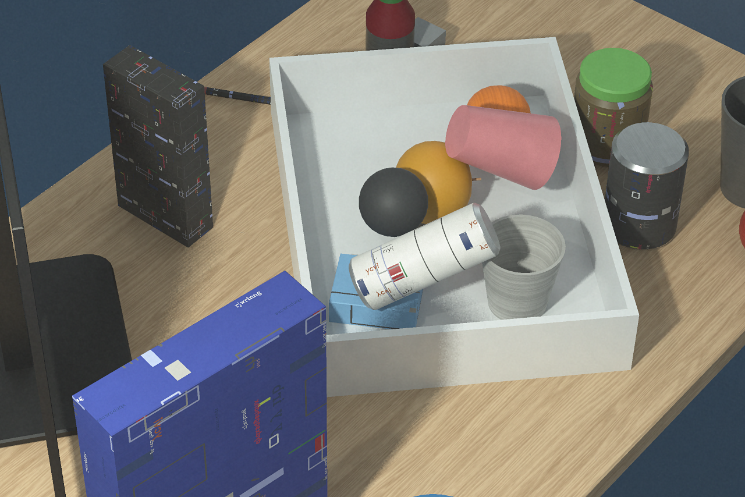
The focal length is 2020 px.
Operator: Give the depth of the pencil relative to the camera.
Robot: approx. 214 cm
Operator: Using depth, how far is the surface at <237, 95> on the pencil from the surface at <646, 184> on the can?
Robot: approx. 47 cm
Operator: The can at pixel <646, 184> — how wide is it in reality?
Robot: approx. 7 cm
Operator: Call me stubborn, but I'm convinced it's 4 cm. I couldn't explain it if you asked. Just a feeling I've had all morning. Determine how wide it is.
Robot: approx. 7 cm
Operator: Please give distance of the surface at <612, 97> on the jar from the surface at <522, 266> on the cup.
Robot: approx. 20 cm
